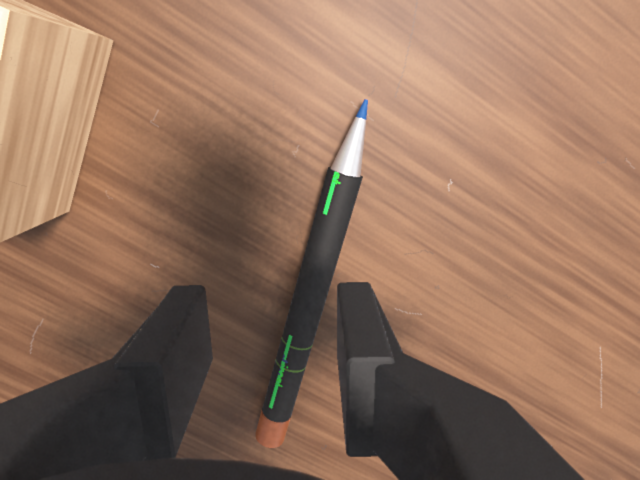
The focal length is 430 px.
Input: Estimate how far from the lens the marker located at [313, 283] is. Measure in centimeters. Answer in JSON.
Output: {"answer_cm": 15.7}
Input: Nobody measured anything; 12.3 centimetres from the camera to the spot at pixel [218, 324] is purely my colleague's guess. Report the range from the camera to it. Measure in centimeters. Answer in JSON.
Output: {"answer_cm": 17.7}
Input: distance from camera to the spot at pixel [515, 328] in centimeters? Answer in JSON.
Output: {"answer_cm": 17.8}
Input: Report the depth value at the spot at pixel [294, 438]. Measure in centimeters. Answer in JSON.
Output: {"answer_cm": 19.5}
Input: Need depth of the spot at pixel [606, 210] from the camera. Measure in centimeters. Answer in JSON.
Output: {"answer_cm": 16.3}
